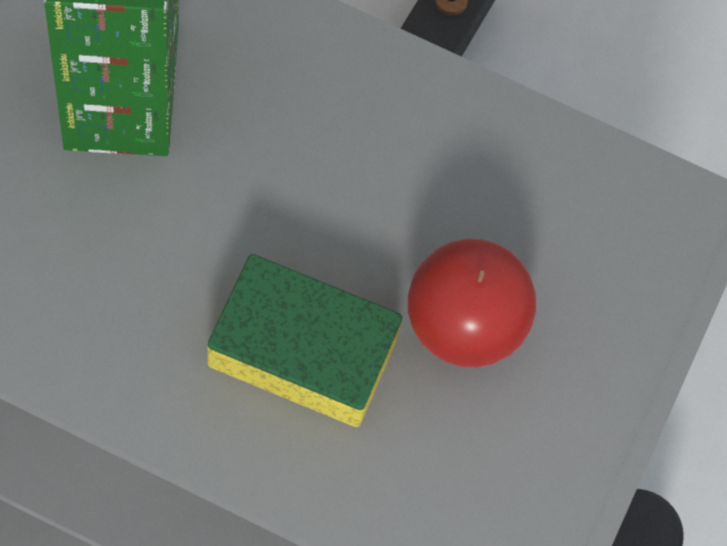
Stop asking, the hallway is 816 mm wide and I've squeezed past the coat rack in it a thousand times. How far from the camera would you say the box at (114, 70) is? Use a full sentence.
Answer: The box at (114, 70) sits 1058 mm from the camera.
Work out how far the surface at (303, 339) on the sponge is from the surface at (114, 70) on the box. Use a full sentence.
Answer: As the crow flies, the surface at (303, 339) on the sponge to the surface at (114, 70) on the box is 176 mm.
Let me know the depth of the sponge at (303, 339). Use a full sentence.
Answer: In camera coordinates, the sponge at (303, 339) has a depth of 1077 mm.
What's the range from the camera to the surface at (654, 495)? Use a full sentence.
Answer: Seen from the camera, the surface at (654, 495) lies at a depth of 1465 mm.
